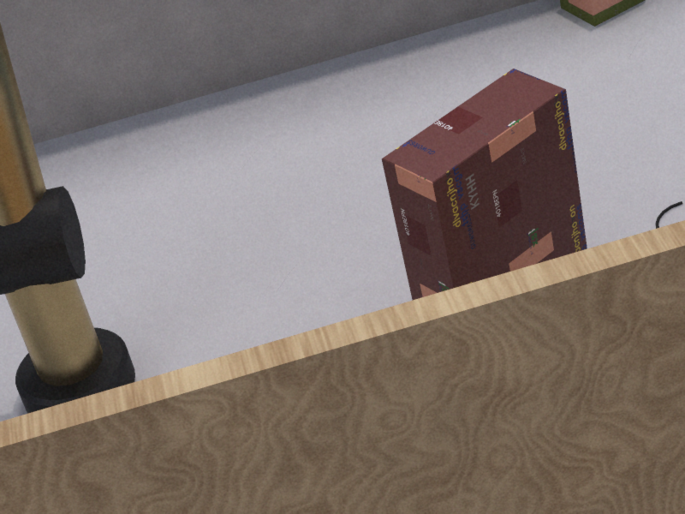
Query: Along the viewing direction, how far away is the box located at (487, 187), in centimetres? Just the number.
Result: 143.2
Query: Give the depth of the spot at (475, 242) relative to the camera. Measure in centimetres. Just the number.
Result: 144.9
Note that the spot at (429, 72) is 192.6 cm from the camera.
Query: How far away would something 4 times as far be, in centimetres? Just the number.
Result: 770.4
